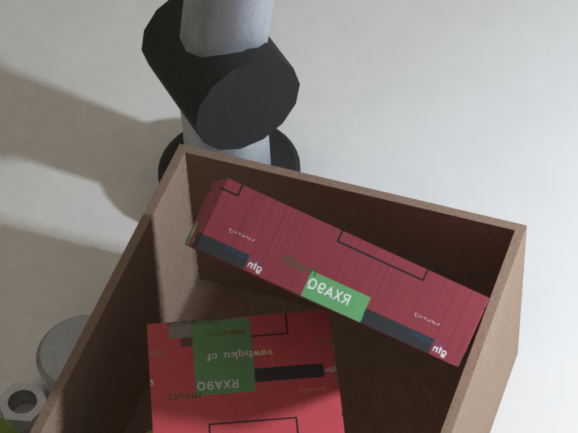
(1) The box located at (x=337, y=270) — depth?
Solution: I'd estimate 1.52 m.
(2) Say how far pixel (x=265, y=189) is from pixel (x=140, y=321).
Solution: It's about 0.15 m.
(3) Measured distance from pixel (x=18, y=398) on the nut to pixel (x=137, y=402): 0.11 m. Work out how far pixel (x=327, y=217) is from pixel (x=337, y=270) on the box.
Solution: 0.26 m
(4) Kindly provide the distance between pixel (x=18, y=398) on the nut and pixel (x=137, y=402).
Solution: No need to estimate: it's 0.11 m.
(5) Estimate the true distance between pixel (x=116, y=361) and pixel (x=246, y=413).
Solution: 0.18 m
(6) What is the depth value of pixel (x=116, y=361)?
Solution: That's 1.86 m.
